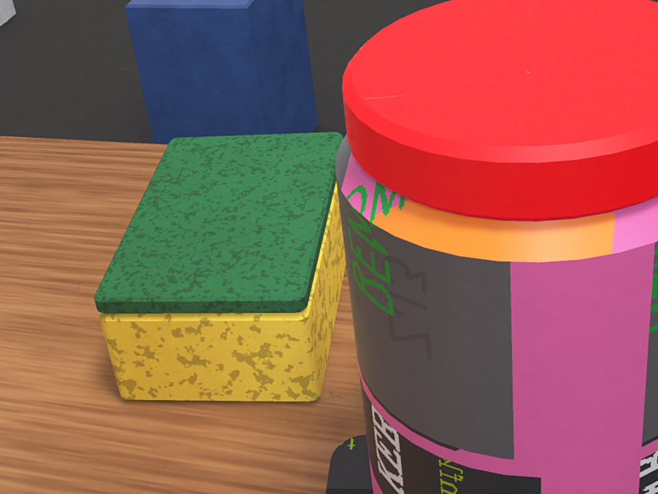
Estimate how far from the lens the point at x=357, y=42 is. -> 252.1 centimeters
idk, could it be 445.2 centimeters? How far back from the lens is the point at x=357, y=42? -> 252.1 centimeters
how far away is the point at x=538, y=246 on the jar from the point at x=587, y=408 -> 3.8 centimeters
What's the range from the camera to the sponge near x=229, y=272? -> 33.2 centimeters
